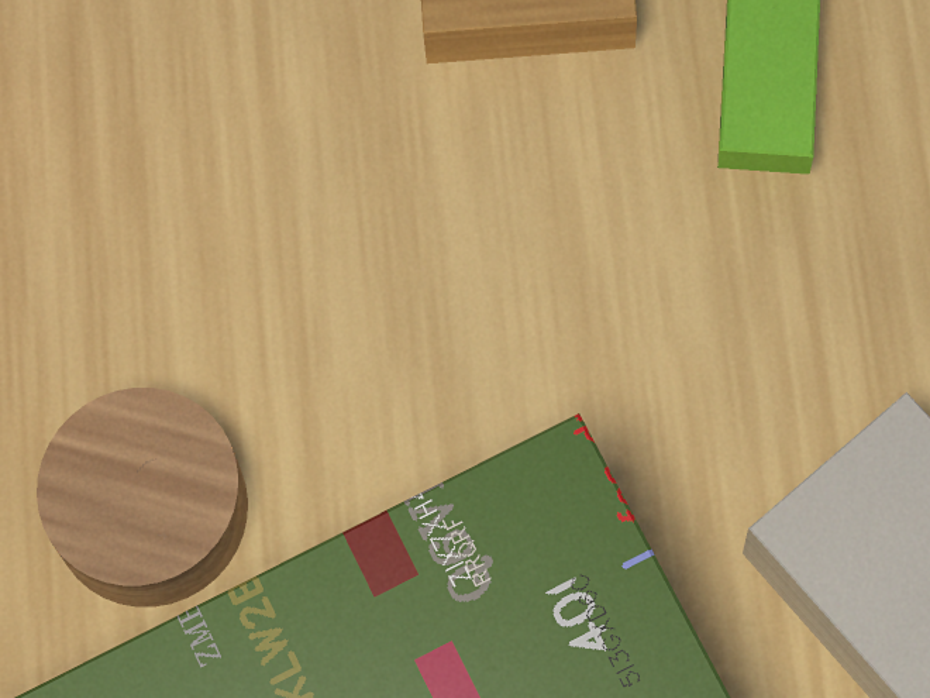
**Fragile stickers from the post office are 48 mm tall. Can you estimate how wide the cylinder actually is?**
41 mm

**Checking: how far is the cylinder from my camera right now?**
632 mm

